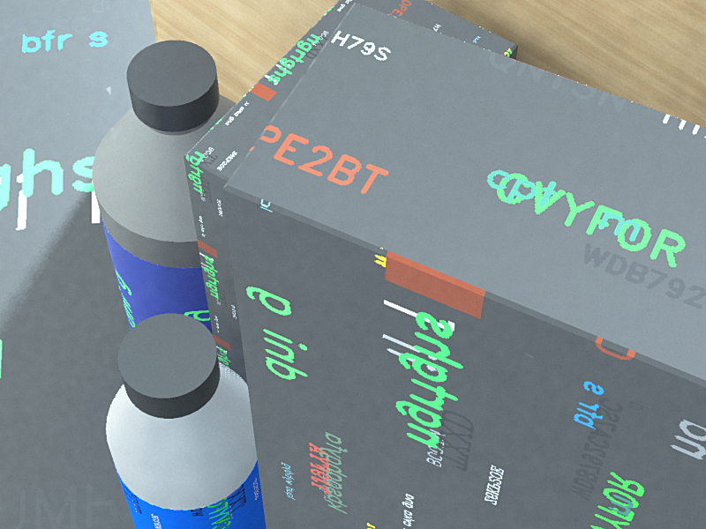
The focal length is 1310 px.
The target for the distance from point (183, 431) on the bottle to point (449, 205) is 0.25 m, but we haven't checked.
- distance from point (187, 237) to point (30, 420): 0.14 m
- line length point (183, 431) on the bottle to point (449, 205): 0.19 m
